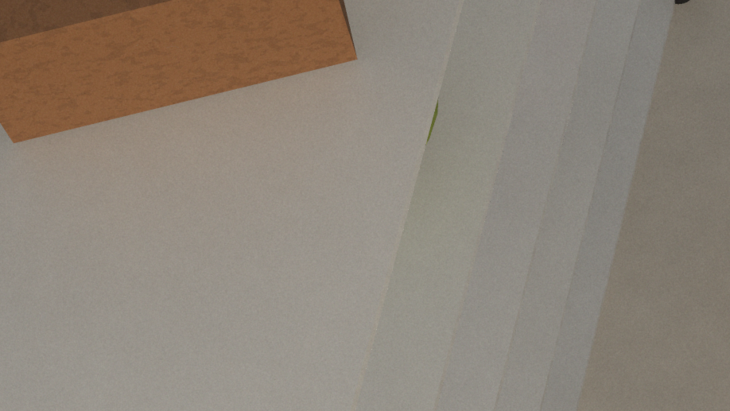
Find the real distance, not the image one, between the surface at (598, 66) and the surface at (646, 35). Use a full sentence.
The direct distance between the surface at (598, 66) and the surface at (646, 35) works out to 15 cm.

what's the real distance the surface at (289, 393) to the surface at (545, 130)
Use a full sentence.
The 3D distance between the surface at (289, 393) and the surface at (545, 130) comes to 31 cm.

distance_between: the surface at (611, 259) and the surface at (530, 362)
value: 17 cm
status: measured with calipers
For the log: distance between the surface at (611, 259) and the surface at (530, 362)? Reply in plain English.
Straight-line distance, the surface at (611, 259) to the surface at (530, 362): 17 cm.

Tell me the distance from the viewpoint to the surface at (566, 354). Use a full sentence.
The camera is separated from the surface at (566, 354) by 135 cm.

